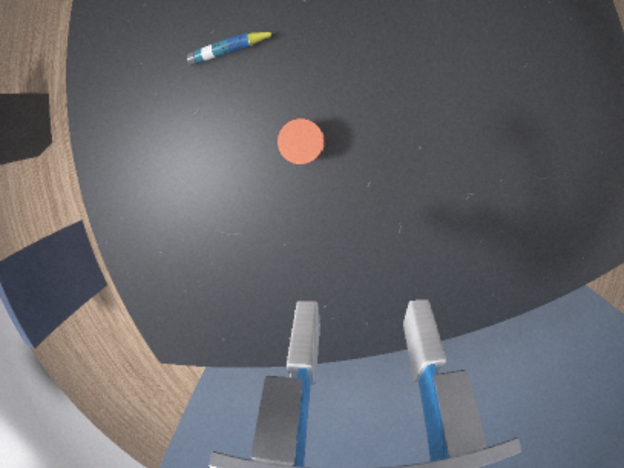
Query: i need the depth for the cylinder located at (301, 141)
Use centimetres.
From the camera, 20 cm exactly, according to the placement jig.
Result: 20 cm
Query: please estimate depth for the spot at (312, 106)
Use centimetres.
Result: about 22.4 cm
